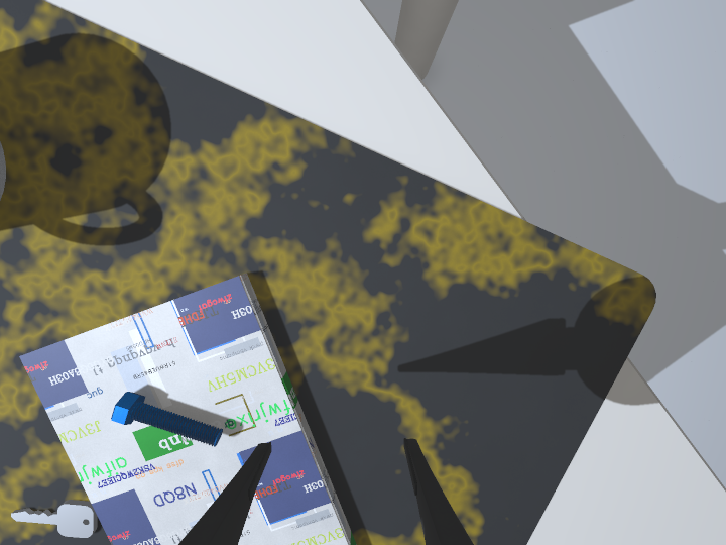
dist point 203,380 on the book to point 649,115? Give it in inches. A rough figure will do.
44 inches
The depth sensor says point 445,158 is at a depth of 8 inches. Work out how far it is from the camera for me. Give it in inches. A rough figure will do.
8 inches
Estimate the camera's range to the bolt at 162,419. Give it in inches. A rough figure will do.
8 inches
